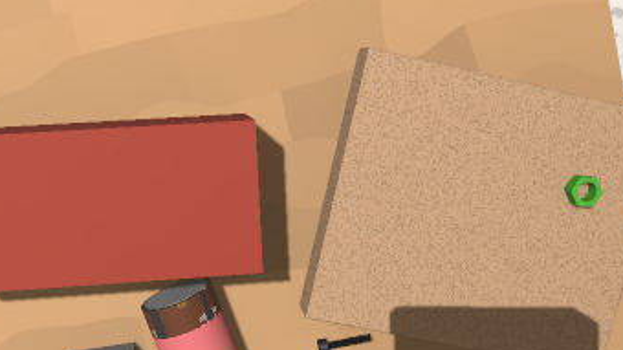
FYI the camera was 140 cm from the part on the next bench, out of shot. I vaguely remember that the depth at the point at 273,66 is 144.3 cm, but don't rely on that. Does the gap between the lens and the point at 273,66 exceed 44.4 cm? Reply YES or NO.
NO.

